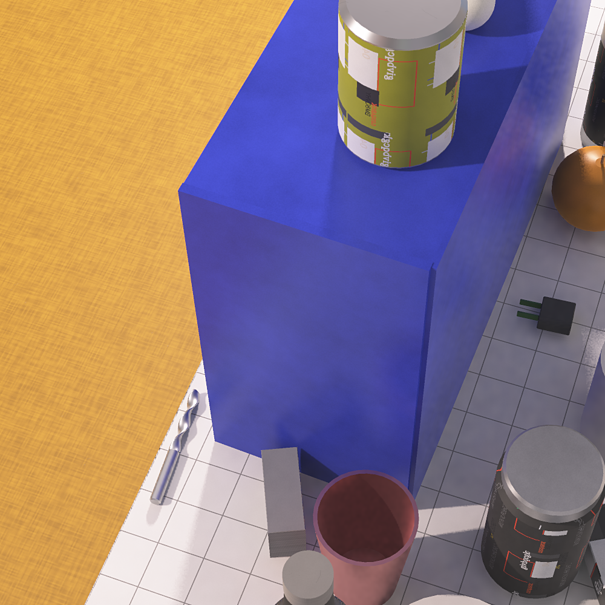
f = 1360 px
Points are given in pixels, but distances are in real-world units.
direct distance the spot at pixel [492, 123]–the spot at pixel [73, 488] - 115 cm
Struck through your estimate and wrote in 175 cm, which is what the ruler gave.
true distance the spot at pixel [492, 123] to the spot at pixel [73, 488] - 175 cm
